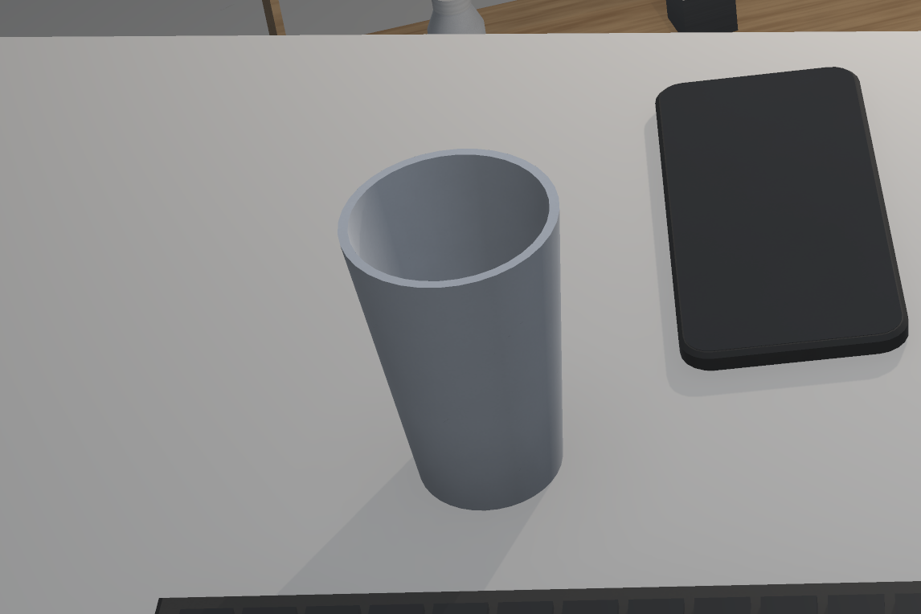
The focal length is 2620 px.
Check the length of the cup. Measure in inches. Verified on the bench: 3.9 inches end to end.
3.9
